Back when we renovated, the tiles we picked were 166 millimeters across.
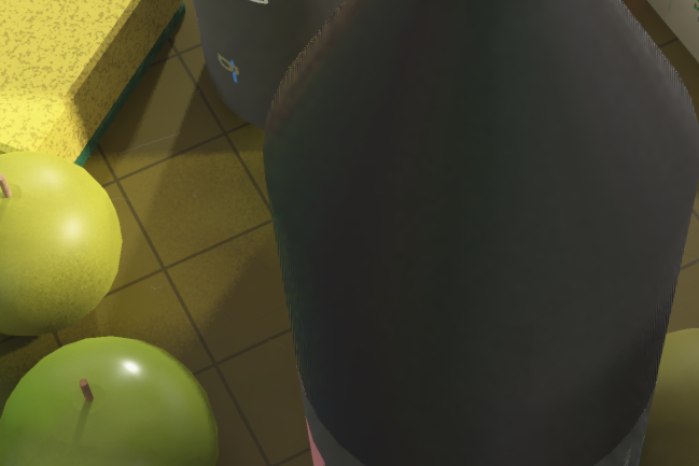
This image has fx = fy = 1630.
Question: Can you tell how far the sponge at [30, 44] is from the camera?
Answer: Around 606 millimeters

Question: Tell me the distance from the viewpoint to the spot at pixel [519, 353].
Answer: Around 313 millimeters

